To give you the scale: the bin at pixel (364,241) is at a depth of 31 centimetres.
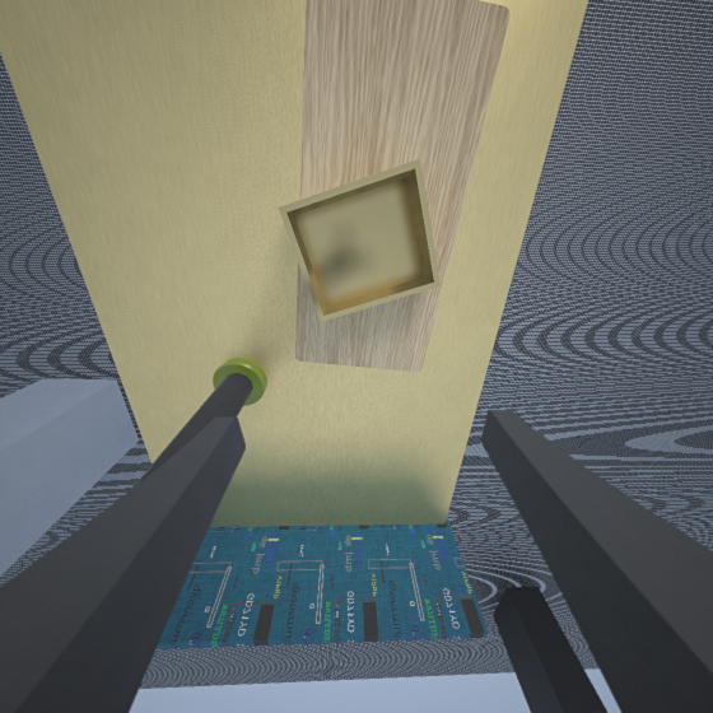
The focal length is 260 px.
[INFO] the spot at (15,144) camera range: 74 centimetres
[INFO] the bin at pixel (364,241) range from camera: 31 centimetres
